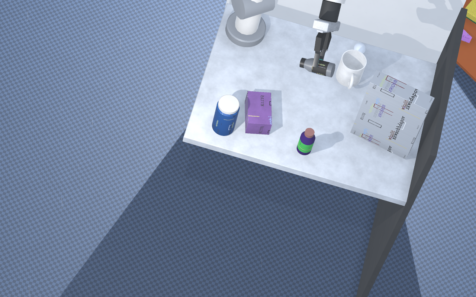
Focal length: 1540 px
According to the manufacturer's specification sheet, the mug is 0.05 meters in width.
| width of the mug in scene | 0.05 meters |
